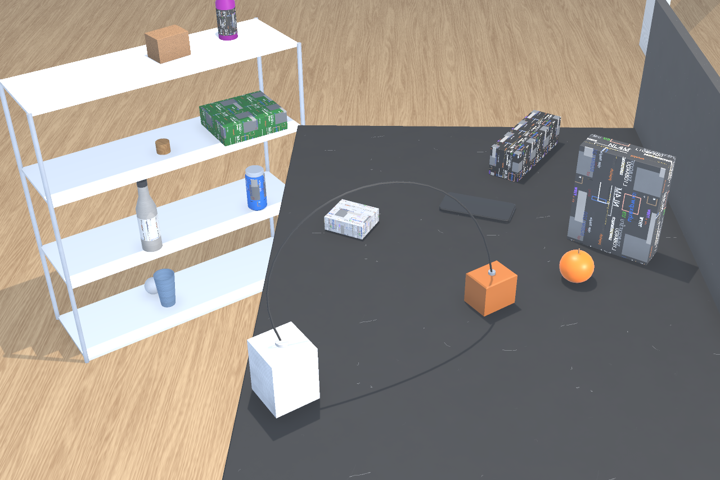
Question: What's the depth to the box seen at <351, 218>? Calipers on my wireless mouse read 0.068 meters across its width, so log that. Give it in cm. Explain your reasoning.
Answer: Actual size ≈ 9.6 cm
Edges: (328, 213), (375, 225)
Apparent size = sqrt((375 - 328)^2 + (225 - 213)^2) = 49 px
Focal length ≈ 920 px
Distance from the camera = focal length * actual size / apparent size = 920 * 9.6 / 49 = 180.2 cm
